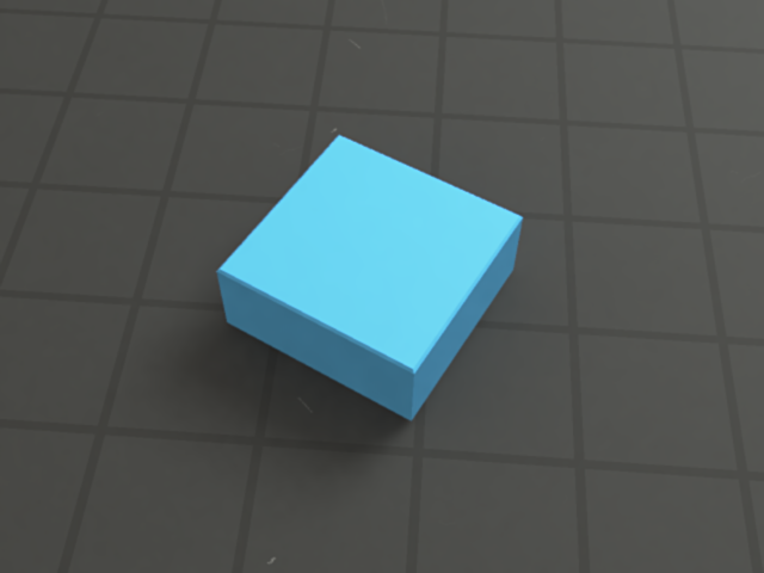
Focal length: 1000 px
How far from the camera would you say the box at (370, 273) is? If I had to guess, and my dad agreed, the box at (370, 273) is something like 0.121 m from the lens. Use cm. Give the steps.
Physical span ≈ 7.0 cm
Edge pixels: (268, 212), (476, 324)
Apparent span = √((476 − 268)² + (324 − 212)²) = 236 px
Distance = focal length × physical span / apparent span = 1000 × 7.0 / 236 = 29.7 cm
